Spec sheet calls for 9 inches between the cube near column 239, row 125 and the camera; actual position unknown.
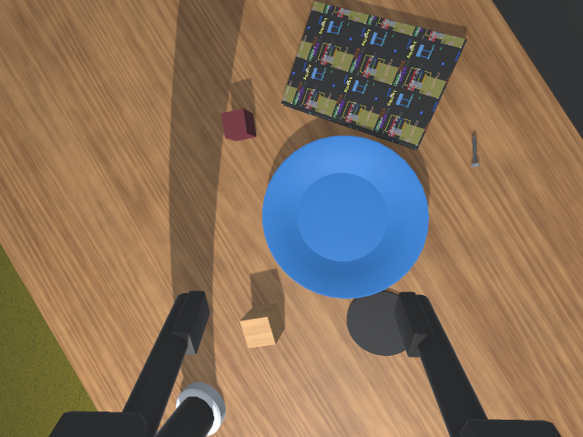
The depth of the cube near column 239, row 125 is 15 inches.
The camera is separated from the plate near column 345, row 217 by 16 inches.
